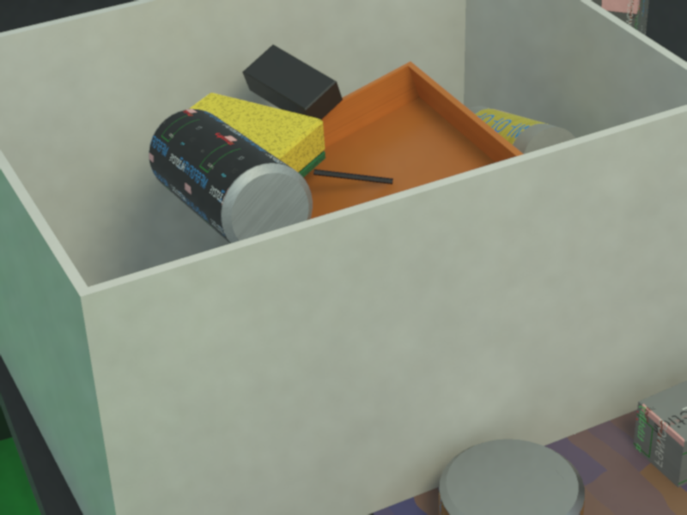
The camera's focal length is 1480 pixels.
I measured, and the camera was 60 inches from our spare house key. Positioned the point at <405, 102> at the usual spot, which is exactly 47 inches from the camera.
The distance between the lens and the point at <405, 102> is 47 inches.
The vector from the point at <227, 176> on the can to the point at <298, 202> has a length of 2 inches.
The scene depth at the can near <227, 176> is 37 inches.
